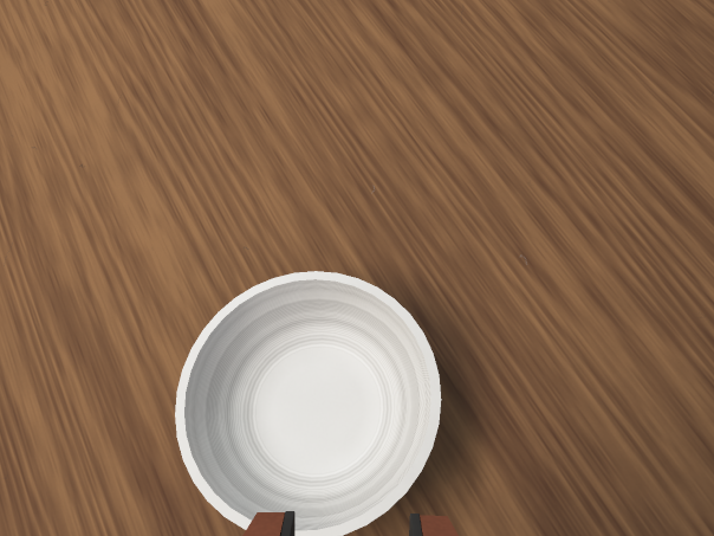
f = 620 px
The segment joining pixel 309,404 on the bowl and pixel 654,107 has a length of 18 cm.
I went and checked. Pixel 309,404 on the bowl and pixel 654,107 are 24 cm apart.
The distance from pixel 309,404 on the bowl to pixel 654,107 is 24 cm.
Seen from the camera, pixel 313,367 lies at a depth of 30 cm.
